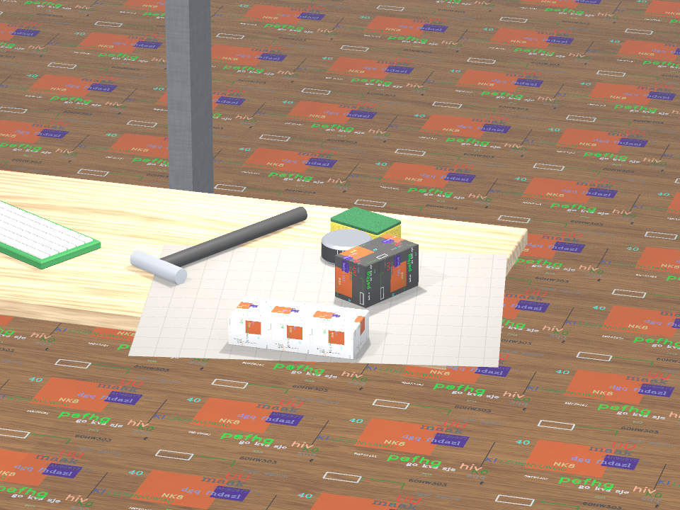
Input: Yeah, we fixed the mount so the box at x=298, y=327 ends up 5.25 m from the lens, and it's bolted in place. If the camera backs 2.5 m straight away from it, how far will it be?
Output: 7.75 m.
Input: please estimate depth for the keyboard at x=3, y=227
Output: 5.71 m.
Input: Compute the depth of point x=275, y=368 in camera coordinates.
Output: 7.29 m.
